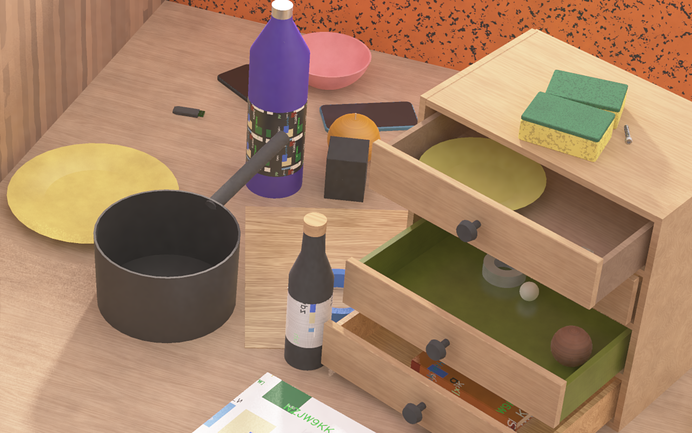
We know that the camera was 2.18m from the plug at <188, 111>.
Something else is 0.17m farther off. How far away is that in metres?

2.35

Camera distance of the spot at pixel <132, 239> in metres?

1.94

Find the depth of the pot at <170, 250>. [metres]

1.96

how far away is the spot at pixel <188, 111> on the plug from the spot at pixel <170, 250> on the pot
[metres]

0.27

